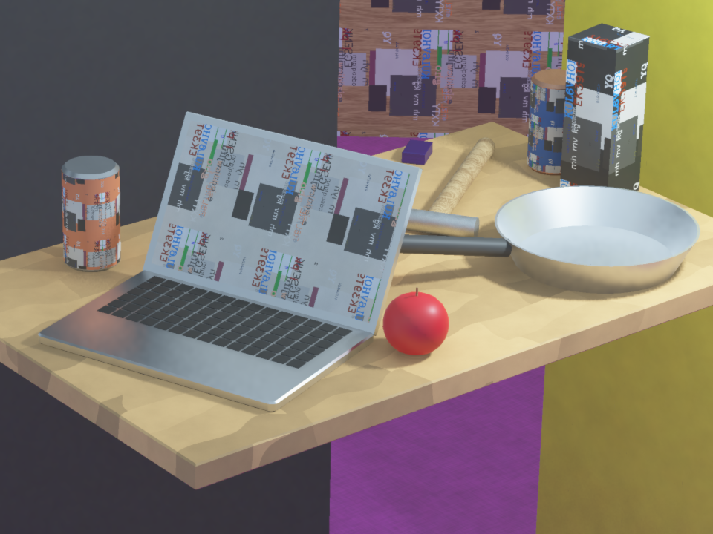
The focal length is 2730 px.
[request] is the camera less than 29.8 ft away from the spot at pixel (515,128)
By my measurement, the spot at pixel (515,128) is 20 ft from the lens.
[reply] Yes.
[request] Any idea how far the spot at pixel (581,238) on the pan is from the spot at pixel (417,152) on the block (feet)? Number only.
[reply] 1
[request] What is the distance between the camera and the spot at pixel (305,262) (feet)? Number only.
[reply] 10
